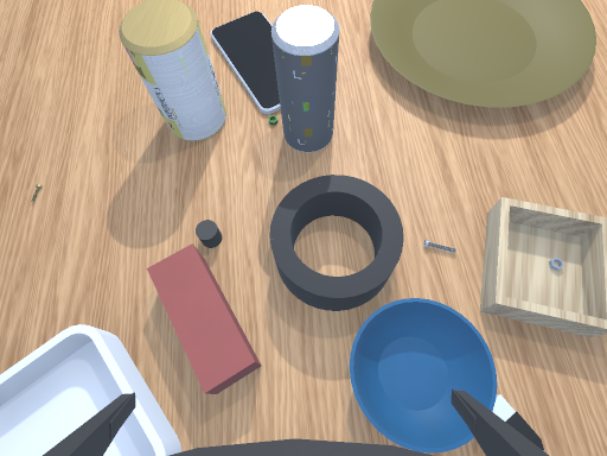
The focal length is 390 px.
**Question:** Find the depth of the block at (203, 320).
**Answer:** 30.6 cm

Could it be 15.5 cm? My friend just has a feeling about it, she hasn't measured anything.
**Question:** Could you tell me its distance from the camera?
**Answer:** 30.6 cm

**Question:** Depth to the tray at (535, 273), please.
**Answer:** 34.9 cm

